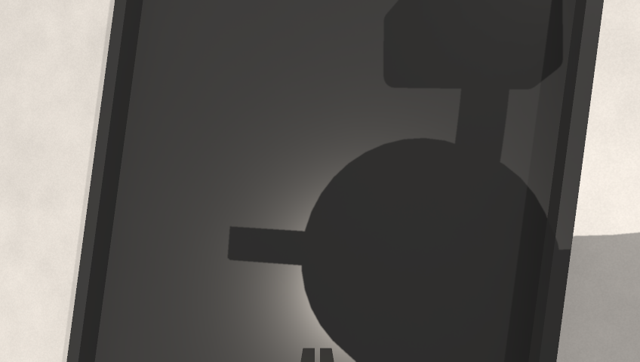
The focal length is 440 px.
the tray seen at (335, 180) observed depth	7 in
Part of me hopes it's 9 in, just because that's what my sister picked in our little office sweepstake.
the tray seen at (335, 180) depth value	7 in
